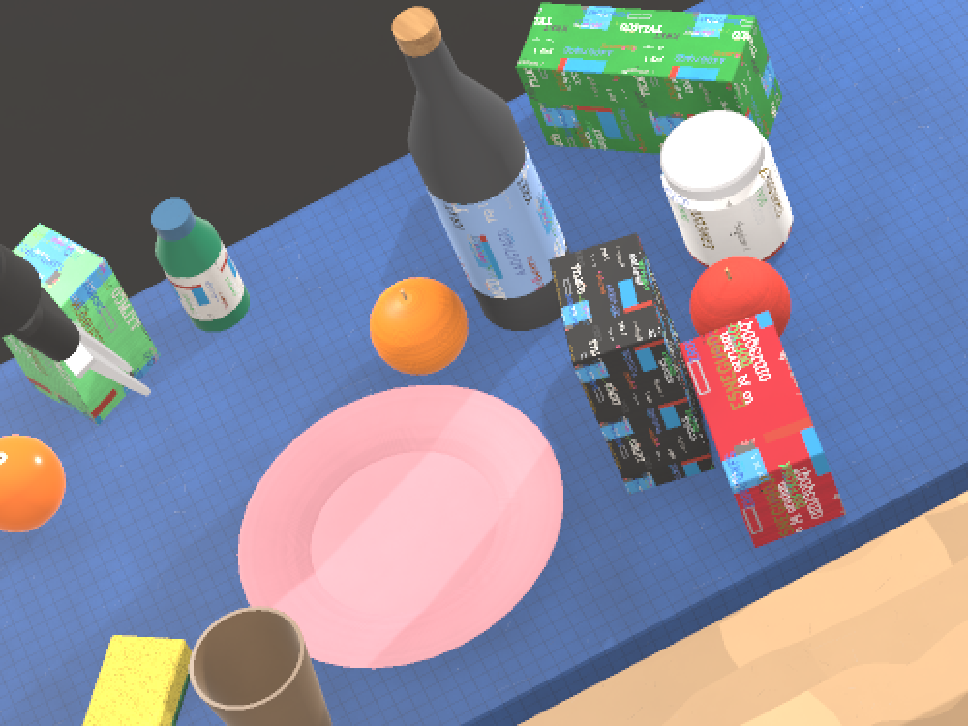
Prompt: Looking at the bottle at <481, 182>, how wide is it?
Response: 0.08 m or so.

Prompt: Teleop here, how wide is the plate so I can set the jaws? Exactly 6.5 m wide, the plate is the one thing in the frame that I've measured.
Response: It looks closer to 0.23 m, so I'd double-check that 6.5 m.

